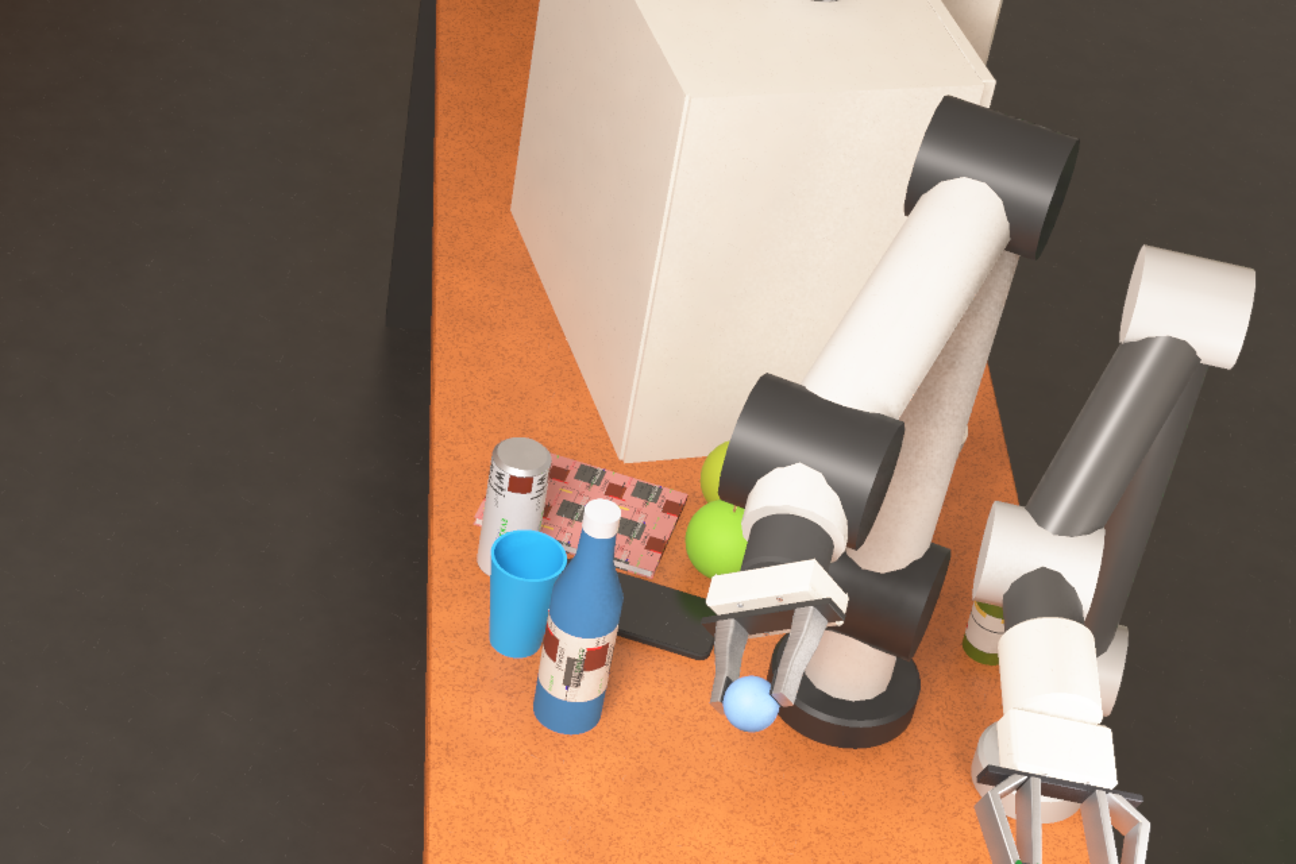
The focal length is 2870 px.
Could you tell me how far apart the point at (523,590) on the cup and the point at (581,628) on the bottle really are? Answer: About 0.1 meters.
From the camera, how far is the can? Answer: About 2.53 meters.
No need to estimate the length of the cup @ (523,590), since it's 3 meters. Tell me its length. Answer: I think there's been a mix-up: it looks like 0.11 meters, not 3 meters.
